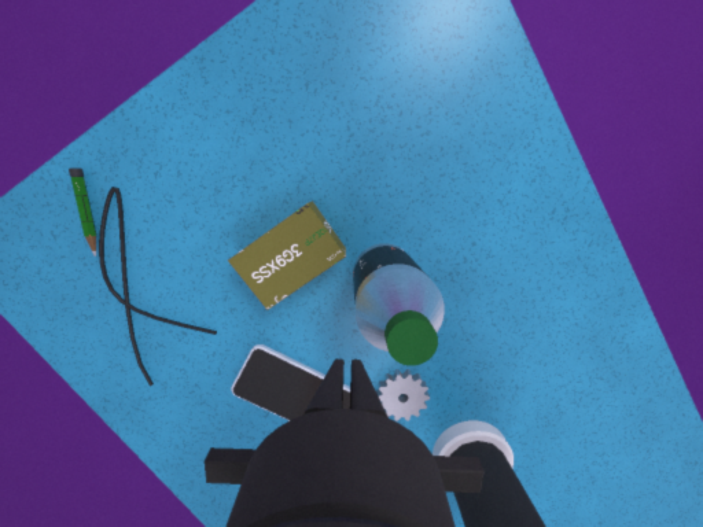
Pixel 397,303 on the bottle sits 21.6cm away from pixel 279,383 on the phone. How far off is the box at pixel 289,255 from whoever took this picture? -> 29.2cm
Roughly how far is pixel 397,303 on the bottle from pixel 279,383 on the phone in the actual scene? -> 21.6cm
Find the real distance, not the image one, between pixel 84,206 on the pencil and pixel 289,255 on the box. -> 20.8cm
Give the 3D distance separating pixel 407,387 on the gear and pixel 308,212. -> 22.1cm
